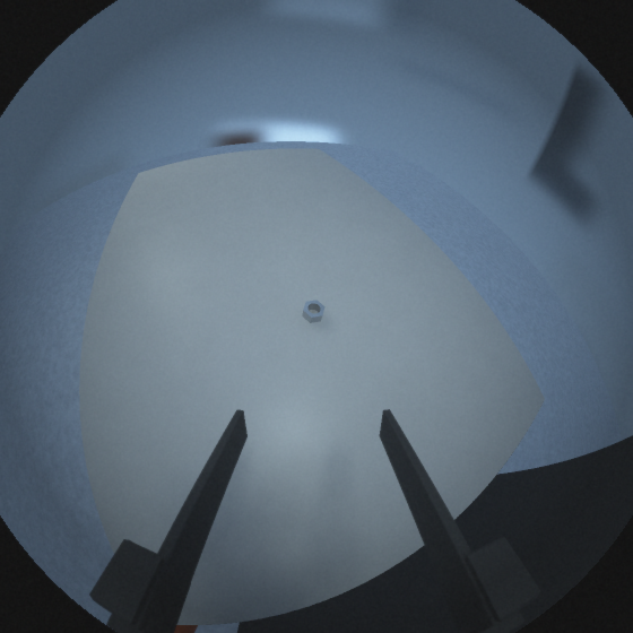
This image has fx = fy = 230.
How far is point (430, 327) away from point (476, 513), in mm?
About 473 millimeters.
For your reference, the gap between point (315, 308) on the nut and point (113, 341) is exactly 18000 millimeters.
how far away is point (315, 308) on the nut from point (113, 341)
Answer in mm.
I think there's been a mix-up: it looks like 291 millimeters, not 18000 millimeters.
